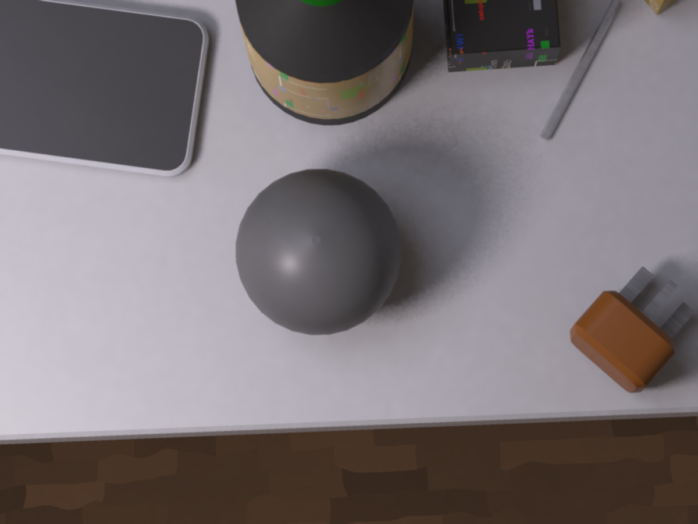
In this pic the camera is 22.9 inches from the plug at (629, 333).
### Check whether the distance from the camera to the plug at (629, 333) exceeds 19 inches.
yes

